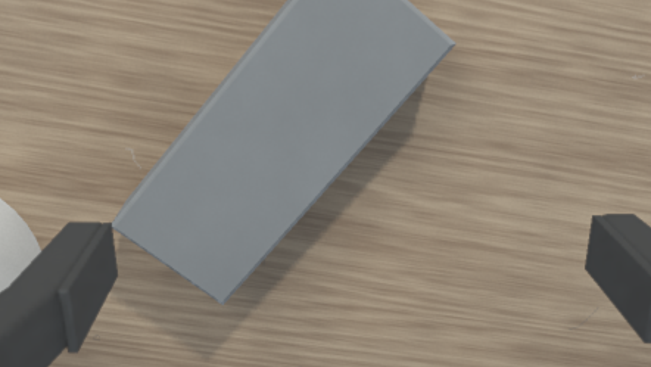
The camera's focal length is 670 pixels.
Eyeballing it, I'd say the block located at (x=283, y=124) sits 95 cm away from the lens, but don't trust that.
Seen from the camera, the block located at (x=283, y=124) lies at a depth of 21 cm.
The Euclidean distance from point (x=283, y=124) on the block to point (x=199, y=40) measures 5 cm.
